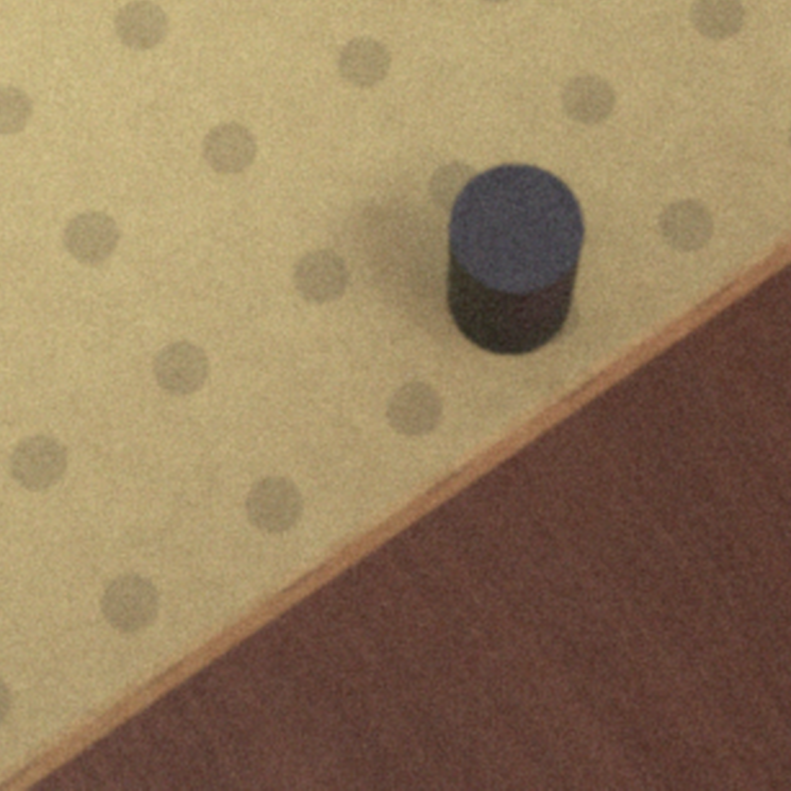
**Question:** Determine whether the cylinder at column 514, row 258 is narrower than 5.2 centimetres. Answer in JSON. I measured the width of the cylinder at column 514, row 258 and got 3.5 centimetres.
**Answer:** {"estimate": true}

